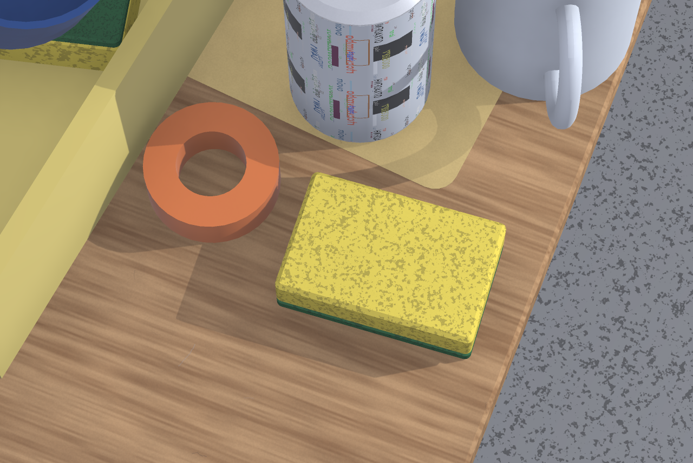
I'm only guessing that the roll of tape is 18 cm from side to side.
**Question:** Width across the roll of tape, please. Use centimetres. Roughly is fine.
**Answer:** 6

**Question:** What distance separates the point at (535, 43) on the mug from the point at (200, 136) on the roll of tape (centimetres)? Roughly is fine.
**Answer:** 16

